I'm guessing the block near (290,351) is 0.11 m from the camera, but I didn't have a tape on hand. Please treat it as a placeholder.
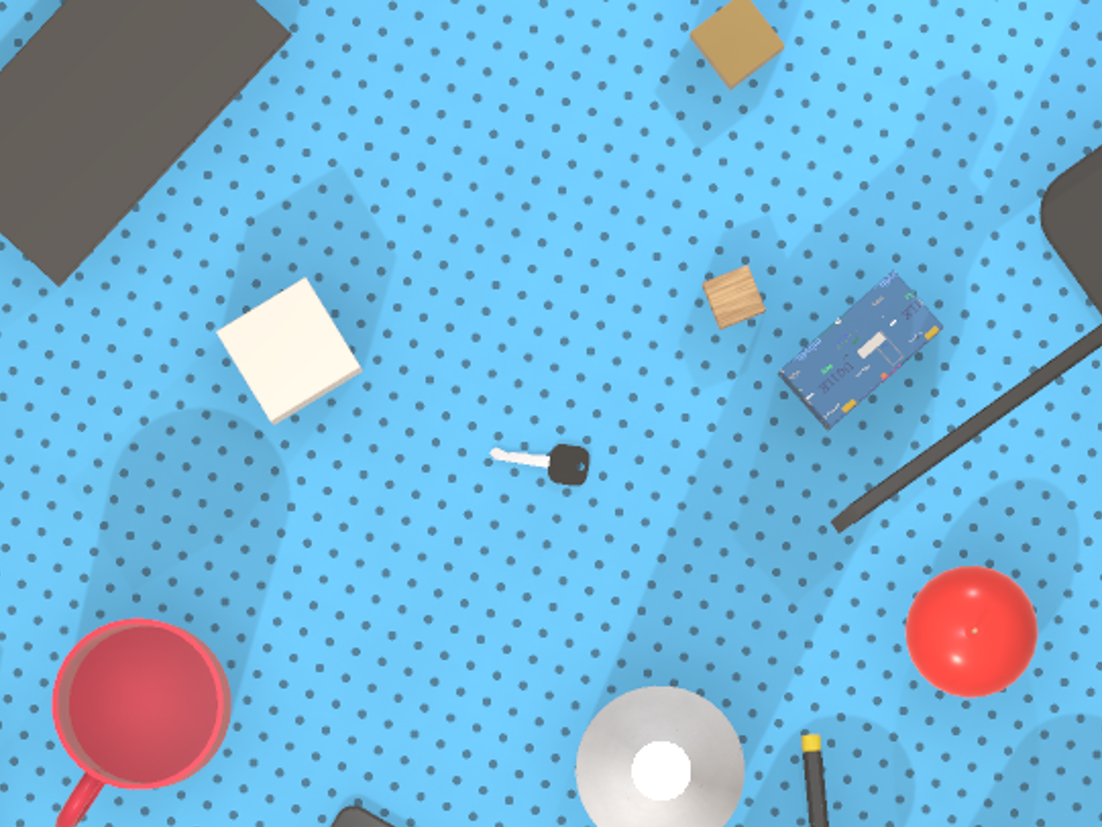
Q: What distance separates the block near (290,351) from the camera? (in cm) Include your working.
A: Actual size ≈ 5.5 cm
Opposite edges: (246, 377), (333, 324)
Size in pixels = √((333 − 246)² + (377 − 324)²) = 102 px
Focal length ≈ 8970 px
Depth = focal length × actual size ÷ size in pixels = 8970 × 5.5 ÷ 102 = 483.7 cm
